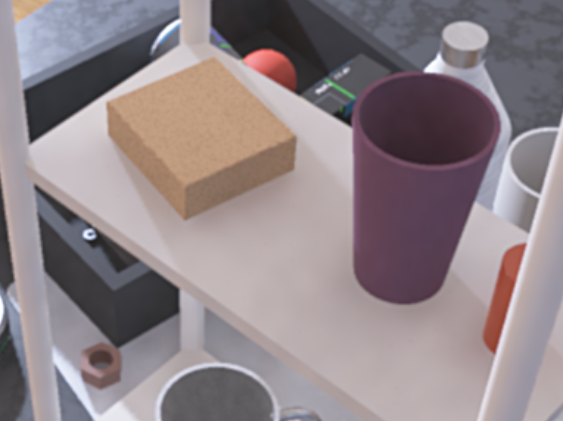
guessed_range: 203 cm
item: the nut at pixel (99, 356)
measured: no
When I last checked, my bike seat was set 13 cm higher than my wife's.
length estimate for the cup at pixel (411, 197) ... 12 cm.
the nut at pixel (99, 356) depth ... 112 cm.
